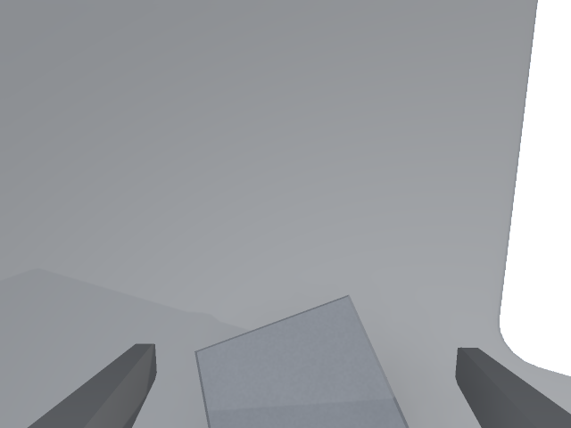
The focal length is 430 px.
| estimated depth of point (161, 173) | 22.3 cm |
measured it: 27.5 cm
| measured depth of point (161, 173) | 27.5 cm |
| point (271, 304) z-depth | 20.9 cm |
